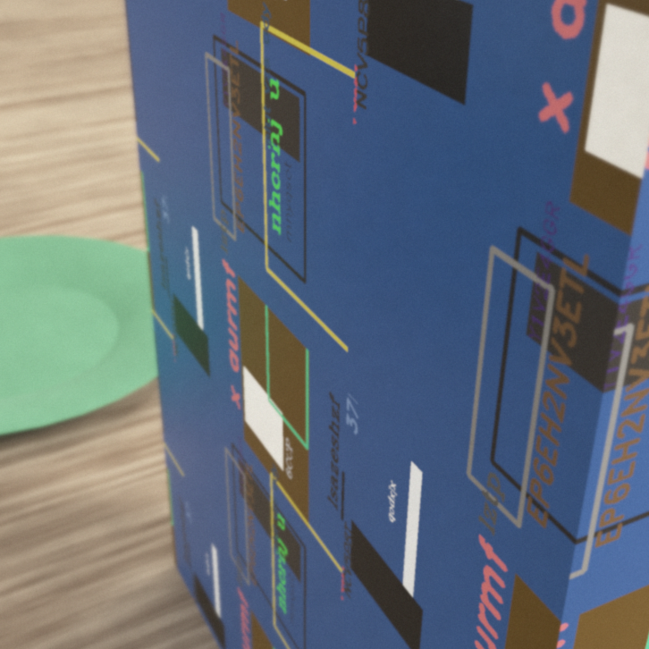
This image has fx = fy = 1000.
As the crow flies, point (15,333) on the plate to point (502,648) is 393 mm.
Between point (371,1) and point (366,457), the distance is 84 mm.
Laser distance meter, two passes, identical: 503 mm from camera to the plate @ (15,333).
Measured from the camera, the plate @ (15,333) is 503 mm away.
